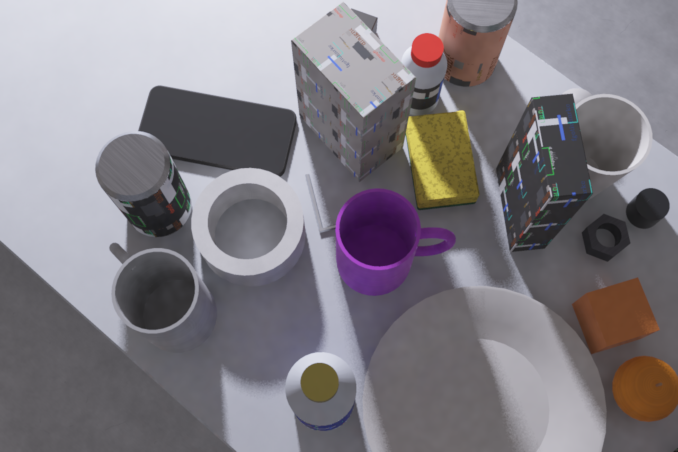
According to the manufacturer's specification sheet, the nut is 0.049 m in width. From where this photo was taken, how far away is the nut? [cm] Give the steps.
True size = 4.9 cm (from the question)
Opposite edges: (586, 252), (625, 221)
Size in the image = √((625 − 586)² + (252 − 221)²) = 50 px
Focal length ≈ 850 px
Depth = focal length × true size / size in the image = 850 × 4.9 / 50 = 83.3 cm
